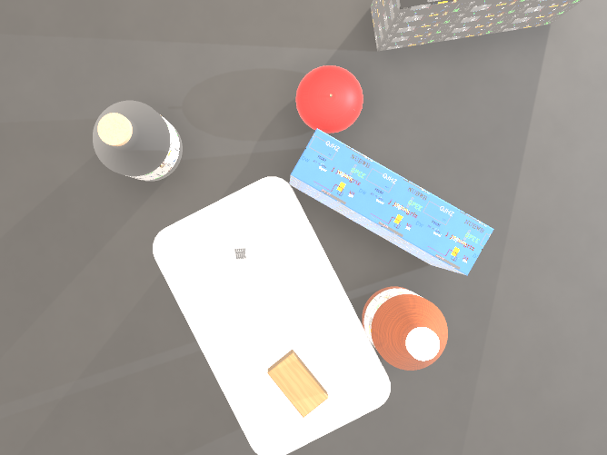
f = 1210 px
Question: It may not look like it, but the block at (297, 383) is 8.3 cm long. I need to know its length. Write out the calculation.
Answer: Actual size ≈ 8.3 cm, as given
So the length is 8.3 cm.
